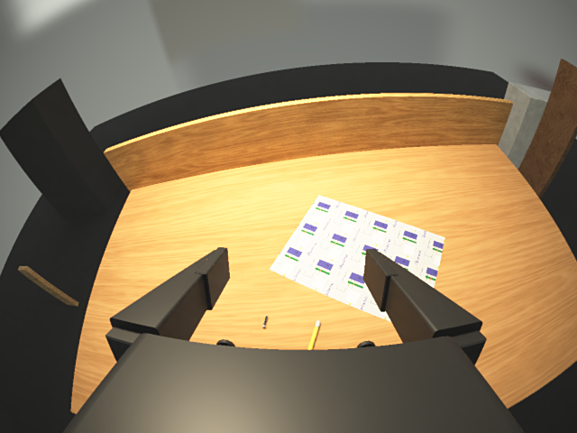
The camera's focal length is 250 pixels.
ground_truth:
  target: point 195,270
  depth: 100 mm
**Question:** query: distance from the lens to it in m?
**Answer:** 0.1 metres

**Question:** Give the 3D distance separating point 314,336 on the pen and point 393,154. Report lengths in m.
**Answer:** 0.491 metres

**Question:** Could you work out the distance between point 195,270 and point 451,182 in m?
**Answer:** 0.614 metres

